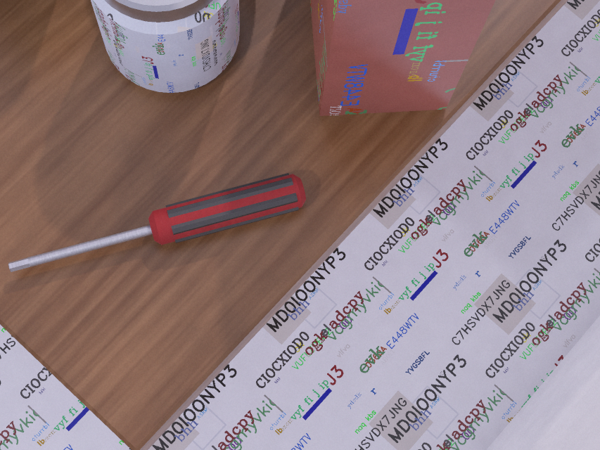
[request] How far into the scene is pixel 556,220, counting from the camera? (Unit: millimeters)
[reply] 1458
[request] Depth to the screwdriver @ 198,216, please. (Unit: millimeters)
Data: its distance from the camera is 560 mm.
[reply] 560
